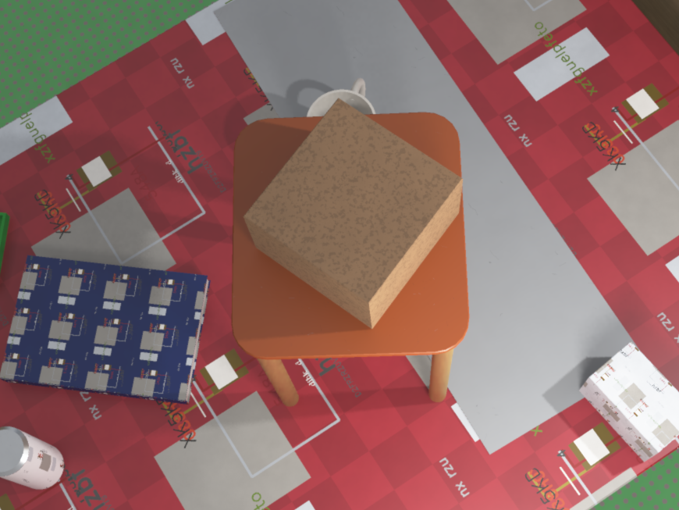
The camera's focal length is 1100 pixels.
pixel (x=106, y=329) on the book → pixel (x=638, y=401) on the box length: 62 cm
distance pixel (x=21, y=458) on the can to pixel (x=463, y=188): 61 cm
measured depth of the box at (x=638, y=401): 120 cm
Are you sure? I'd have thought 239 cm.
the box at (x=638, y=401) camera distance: 120 cm
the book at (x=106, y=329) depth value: 132 cm
